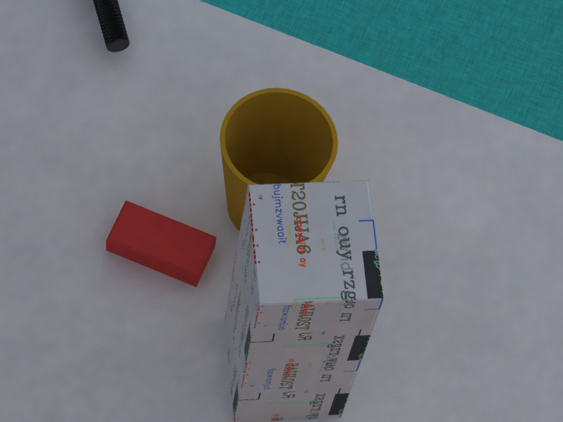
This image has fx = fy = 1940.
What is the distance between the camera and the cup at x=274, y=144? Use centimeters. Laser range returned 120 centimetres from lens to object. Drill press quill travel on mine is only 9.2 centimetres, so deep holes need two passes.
120 centimetres
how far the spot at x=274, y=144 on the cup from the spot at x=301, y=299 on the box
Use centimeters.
22.4 centimetres
